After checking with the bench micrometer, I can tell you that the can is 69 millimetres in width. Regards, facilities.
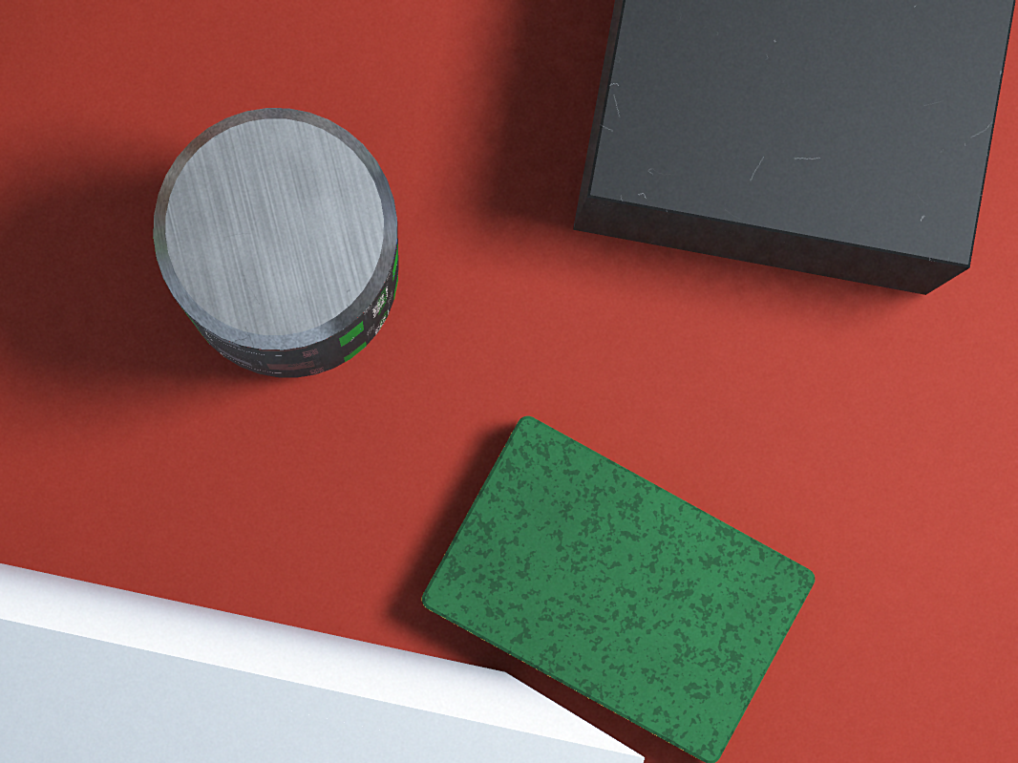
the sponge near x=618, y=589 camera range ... 876 millimetres
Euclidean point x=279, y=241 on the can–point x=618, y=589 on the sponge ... 162 millimetres
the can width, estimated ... 69 millimetres
